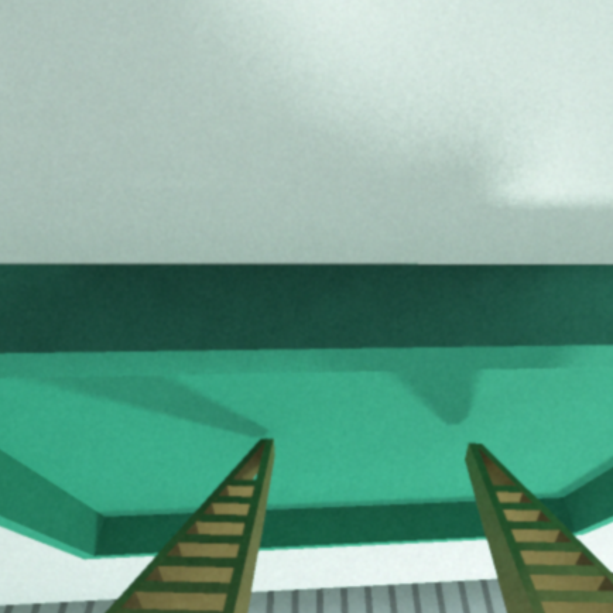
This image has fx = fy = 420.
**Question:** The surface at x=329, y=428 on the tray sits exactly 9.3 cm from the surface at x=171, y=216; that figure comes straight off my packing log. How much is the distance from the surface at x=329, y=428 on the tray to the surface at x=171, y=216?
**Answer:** 9.3 cm.

